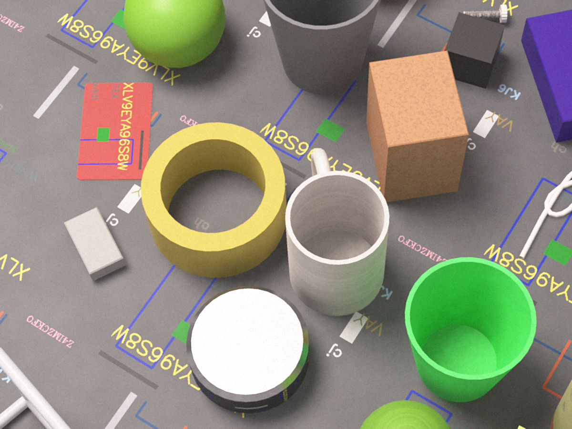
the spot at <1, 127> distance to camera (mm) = 1000
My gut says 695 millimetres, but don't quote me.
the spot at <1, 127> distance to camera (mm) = 1000
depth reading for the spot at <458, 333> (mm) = 910
